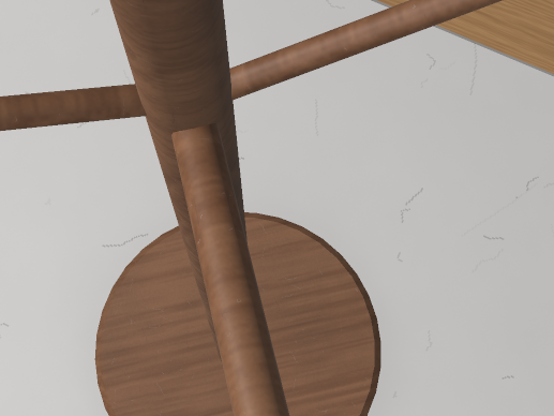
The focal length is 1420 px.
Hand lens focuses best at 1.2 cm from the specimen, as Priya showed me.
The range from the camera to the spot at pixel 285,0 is 67.6 cm.
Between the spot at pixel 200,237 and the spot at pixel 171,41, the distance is 4.7 cm.
